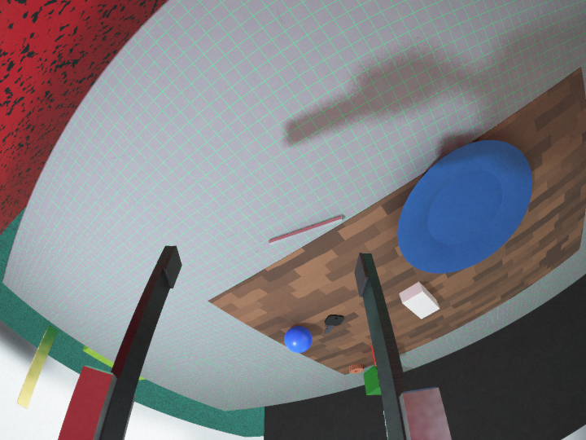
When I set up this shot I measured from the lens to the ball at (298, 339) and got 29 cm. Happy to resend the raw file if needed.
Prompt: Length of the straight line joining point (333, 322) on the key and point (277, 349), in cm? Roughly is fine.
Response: 10

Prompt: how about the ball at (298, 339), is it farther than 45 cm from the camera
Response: Nope

